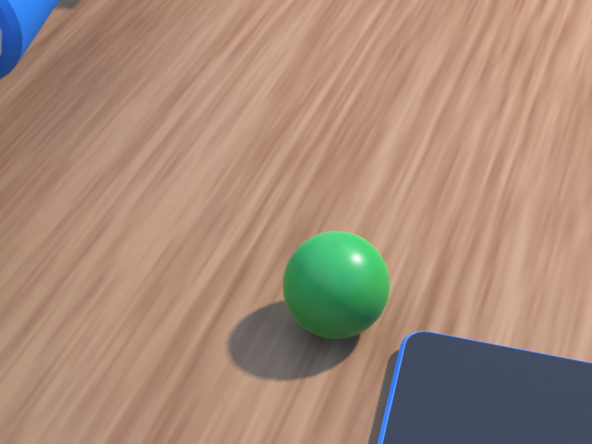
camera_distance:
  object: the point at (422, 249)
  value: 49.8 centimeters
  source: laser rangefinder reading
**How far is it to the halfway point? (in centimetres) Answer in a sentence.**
That comes to 24.9 centimeters.

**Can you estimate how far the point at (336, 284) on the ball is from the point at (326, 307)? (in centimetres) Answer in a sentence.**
A string stretched from the point at (336, 284) on the ball to the point at (326, 307) would measure 0.9 centimeters.

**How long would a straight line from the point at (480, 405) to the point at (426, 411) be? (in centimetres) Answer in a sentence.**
From the point at (480, 405) to the point at (426, 411) it is 2.1 centimeters.

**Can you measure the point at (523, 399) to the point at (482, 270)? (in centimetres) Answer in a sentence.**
The Euclidean distance from the point at (523, 399) to the point at (482, 270) measures 8.2 centimeters.

